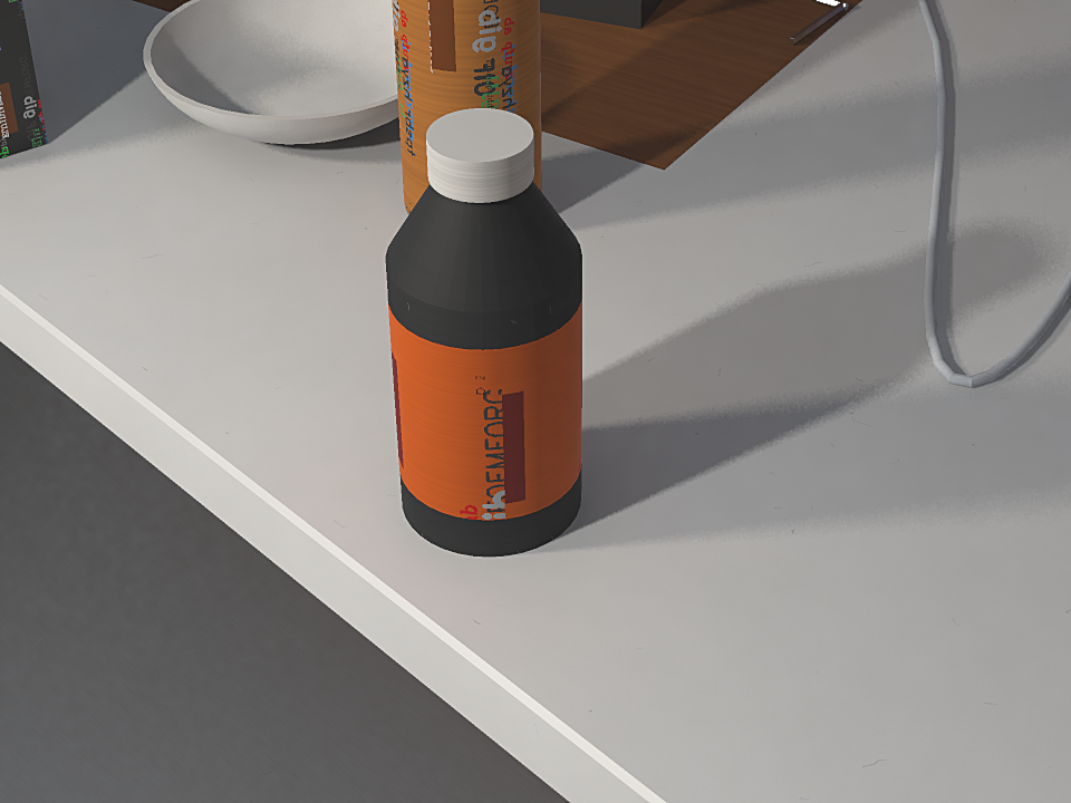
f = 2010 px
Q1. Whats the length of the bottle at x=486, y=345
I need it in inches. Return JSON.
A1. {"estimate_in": 5.4}

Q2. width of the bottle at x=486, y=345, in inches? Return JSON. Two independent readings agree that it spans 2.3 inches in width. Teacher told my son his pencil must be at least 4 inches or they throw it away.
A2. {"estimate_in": 2.3}

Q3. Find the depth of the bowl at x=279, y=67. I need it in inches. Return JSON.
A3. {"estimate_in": 35.7}

